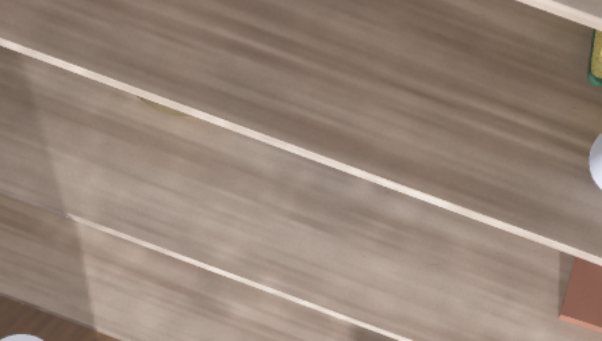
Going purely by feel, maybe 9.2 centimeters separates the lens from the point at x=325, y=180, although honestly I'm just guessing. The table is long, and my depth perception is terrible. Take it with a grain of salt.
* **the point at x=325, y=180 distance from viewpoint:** 90.8 centimeters.
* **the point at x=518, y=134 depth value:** 73.3 centimeters.
